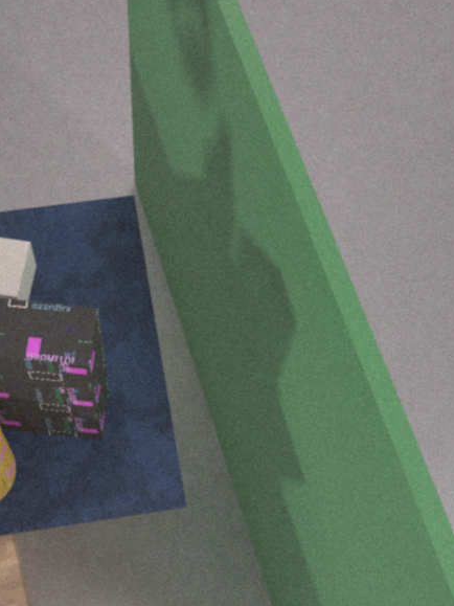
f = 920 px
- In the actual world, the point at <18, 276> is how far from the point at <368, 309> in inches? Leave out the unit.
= 37.4
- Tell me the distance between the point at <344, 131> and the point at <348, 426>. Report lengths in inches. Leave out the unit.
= 48.9
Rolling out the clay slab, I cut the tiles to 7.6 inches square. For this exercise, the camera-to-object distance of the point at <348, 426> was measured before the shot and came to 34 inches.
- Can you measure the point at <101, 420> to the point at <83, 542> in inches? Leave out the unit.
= 26.5
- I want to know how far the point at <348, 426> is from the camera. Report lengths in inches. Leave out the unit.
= 34
